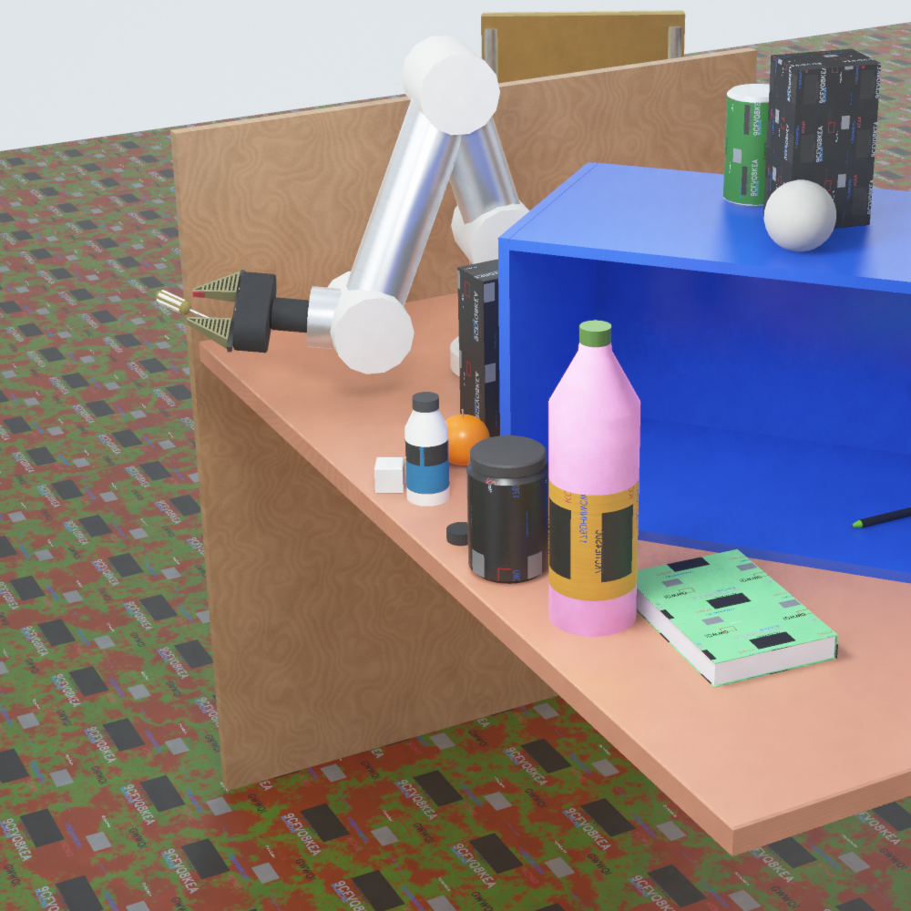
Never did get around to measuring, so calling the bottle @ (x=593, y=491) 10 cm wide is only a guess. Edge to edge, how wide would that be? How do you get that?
Distance ≈ 190.1 cm
Opposite edges: (549, 477), (639, 479)
Span in the image = √((639 − 549)² + (479 − 477)²) = 90 px
Focal length ≈ 1970 px
True span = distance × span in the image ÷ focal length = 190.1 × 90 ÷ 1970 = 8.7 cm
